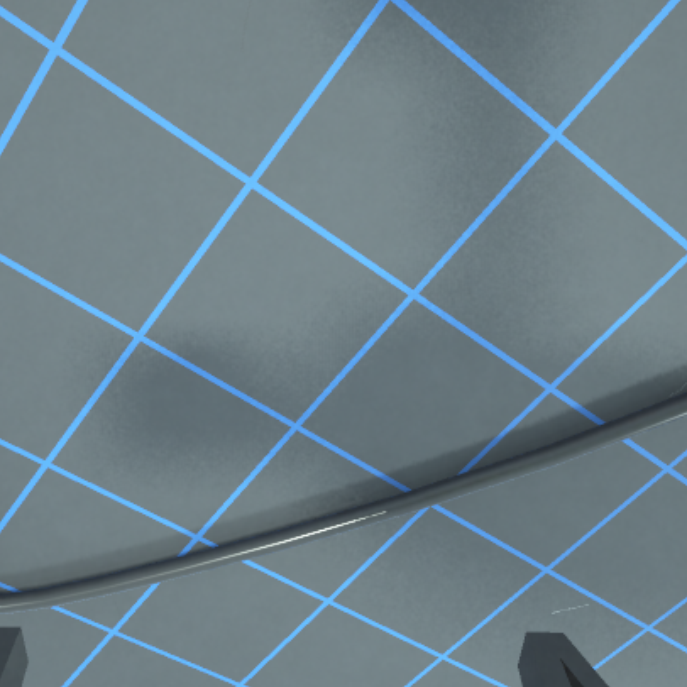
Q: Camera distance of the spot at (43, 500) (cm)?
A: approx. 21.2 cm
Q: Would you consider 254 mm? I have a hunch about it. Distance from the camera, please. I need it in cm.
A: approx. 21.2 cm
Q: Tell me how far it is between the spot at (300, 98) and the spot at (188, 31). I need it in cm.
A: approx. 2.5 cm
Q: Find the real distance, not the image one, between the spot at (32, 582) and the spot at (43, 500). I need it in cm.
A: approx. 3.1 cm
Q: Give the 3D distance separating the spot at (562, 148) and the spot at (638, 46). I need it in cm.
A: approx. 2.3 cm
